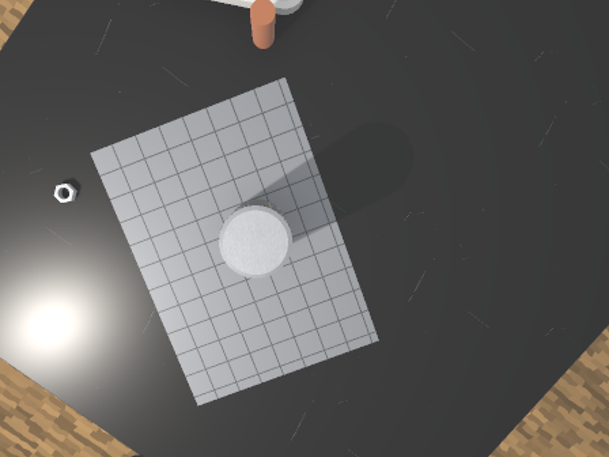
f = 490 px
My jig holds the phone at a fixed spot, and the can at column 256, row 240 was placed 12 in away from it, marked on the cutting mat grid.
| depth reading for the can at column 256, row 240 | 12 in |
